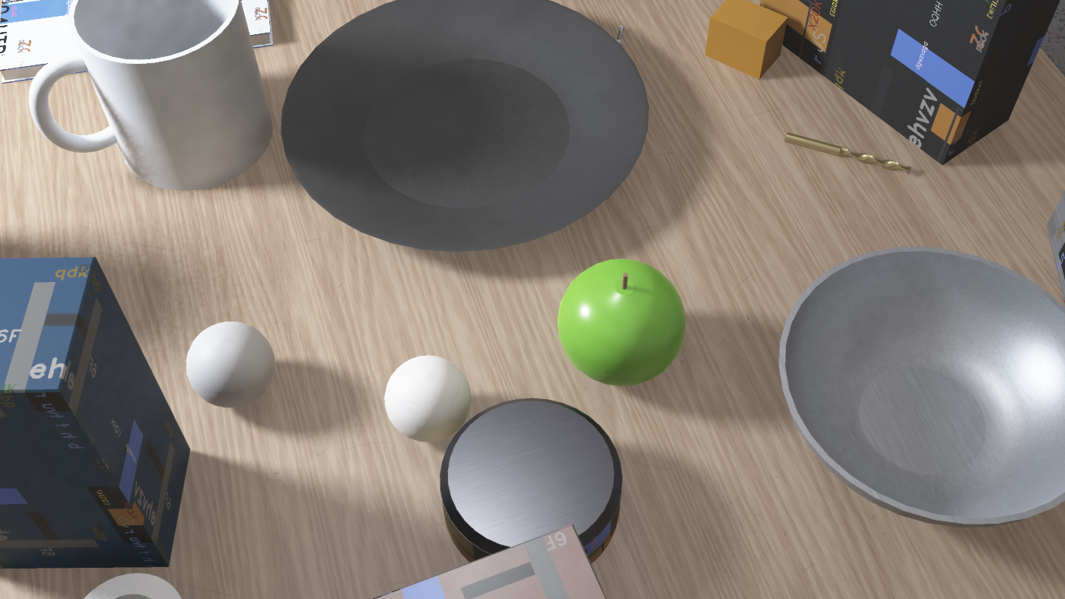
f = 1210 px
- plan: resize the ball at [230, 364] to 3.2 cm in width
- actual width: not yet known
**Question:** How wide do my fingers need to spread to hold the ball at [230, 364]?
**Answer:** I'd estimate 4.3 cm.

